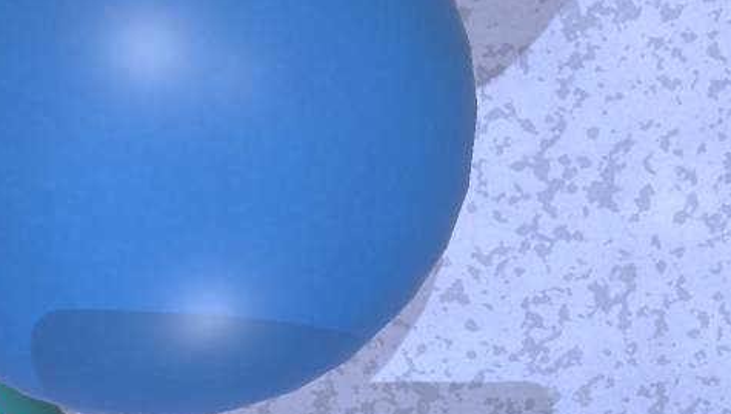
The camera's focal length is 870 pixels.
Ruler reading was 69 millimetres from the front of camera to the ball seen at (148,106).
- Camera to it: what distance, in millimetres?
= 69
